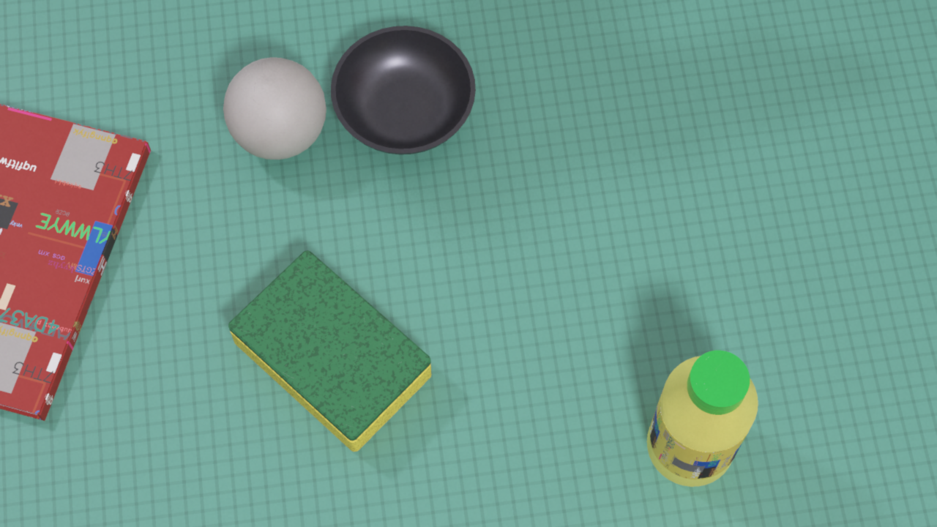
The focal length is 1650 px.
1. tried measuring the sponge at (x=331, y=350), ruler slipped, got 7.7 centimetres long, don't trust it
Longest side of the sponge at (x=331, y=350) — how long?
Approx. 10.2 centimetres
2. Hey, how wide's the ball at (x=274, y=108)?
Approx. 5.9 centimetres
